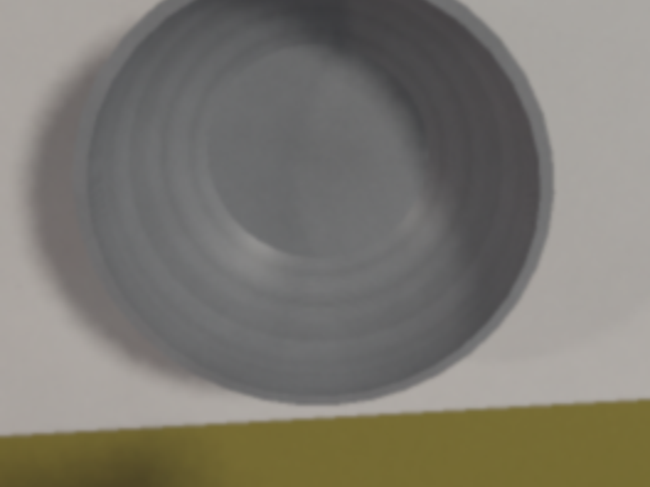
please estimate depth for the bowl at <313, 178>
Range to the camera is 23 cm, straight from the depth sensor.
23 cm.
